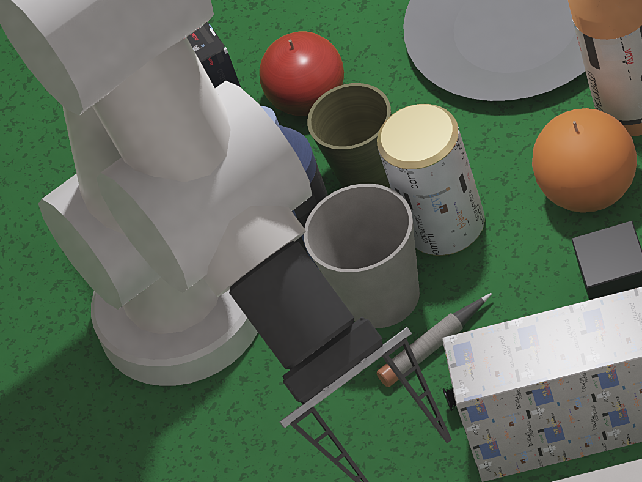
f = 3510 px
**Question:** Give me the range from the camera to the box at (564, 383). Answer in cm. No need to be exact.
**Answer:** 263 cm

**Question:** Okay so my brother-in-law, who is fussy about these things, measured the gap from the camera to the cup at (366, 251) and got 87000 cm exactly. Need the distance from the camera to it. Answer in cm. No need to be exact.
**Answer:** That 87000 cm doesn't fit this picture. I'd estimate 285 cm.

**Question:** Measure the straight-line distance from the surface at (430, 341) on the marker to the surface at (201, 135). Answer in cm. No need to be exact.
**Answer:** 38 cm

